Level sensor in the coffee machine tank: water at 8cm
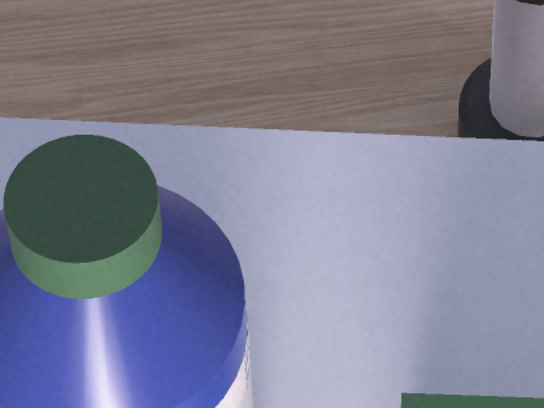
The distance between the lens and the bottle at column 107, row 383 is 61.9cm.
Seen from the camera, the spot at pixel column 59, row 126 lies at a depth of 76.8cm.
